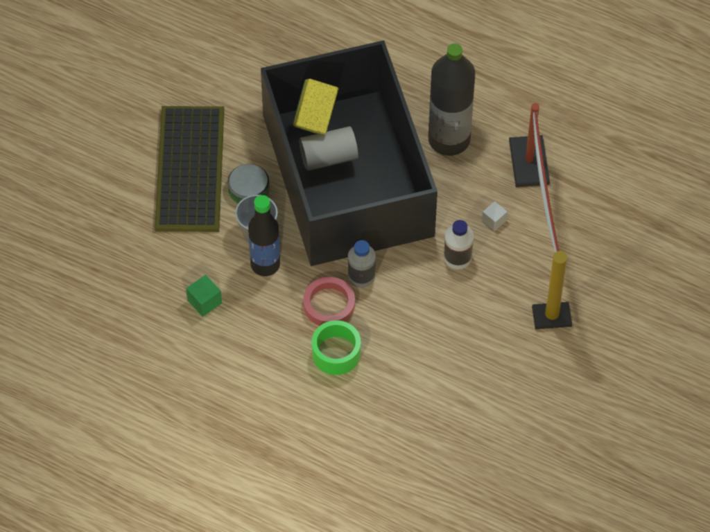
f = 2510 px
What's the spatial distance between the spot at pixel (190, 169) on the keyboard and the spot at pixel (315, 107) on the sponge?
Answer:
roughly 0.3 m
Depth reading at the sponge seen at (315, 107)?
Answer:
5.03 m from the camera.
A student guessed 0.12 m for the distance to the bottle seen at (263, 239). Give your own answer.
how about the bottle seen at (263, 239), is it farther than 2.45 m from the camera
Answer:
Yes
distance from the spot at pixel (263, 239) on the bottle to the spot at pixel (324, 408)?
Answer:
Around 0.35 m, point to point.
